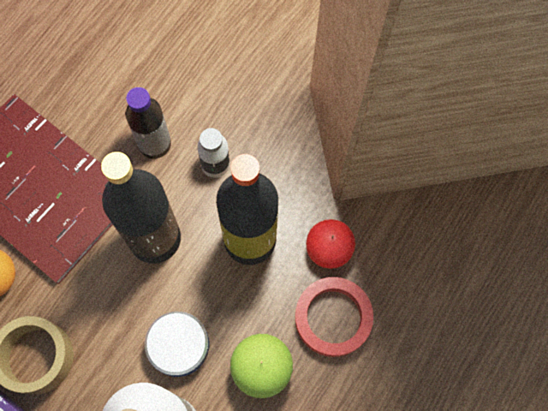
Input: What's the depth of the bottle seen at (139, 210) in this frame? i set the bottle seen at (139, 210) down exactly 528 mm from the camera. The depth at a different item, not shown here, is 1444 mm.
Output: 528 mm from the camera.
